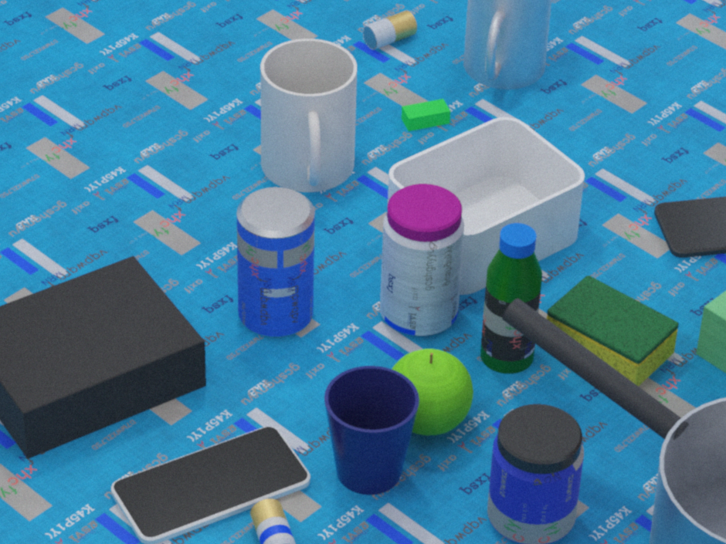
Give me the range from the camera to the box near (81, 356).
189 cm.

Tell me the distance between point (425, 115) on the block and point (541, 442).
53 cm.

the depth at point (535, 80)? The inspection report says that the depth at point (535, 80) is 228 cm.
228 cm.

